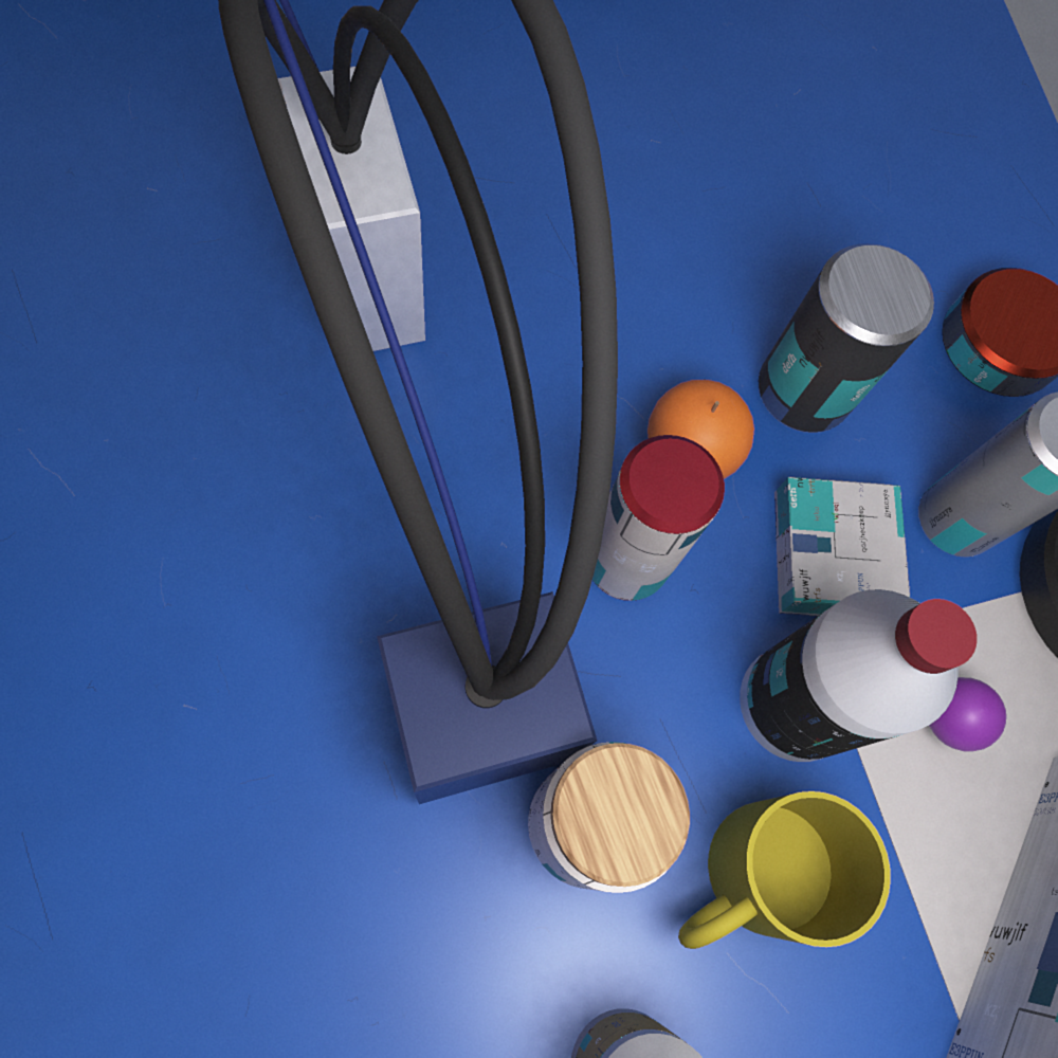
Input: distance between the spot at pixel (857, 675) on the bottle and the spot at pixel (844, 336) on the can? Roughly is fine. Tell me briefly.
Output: Looks like 20 centimetres.
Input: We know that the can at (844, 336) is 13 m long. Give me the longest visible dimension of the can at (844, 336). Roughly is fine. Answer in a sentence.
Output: About 13 centimetres, going by the photo. Is 13 m a typo?
